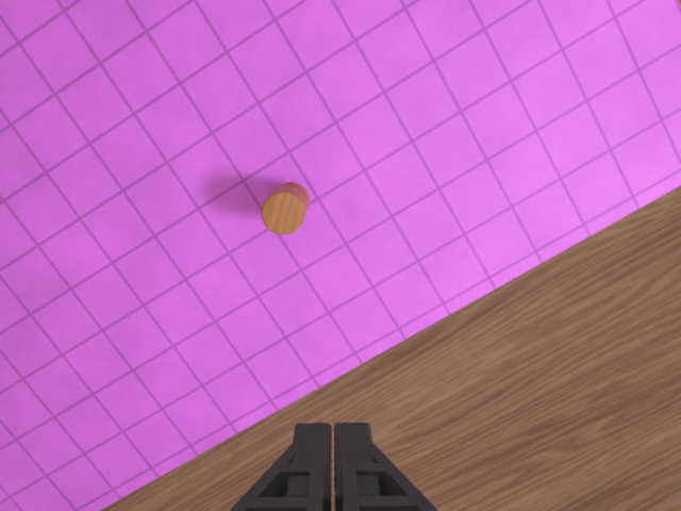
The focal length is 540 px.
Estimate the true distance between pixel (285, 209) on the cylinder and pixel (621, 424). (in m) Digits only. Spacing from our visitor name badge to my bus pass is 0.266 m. 1.431
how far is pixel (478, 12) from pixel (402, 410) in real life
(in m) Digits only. 1.204
